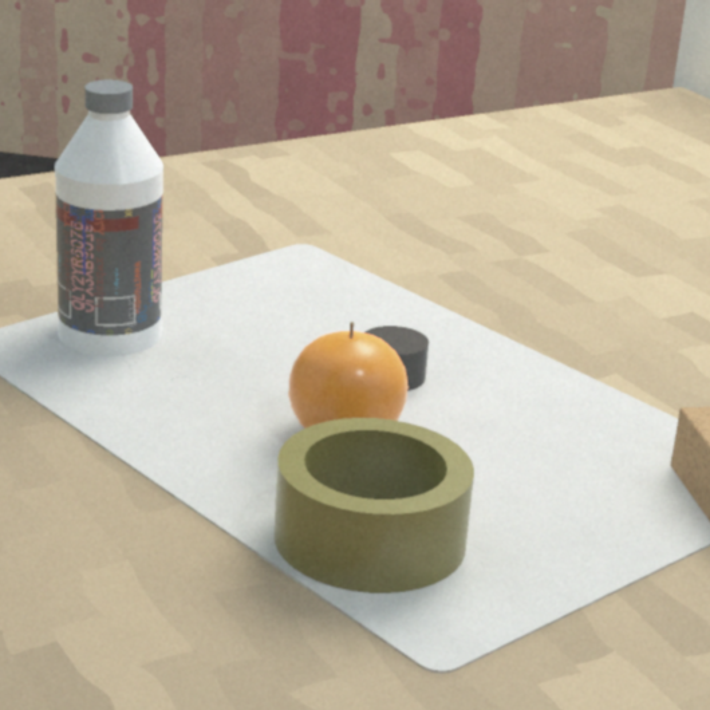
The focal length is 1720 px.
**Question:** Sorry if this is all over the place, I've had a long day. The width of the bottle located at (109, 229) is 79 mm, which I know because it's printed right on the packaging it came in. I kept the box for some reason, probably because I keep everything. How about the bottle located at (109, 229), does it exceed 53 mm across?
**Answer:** yep

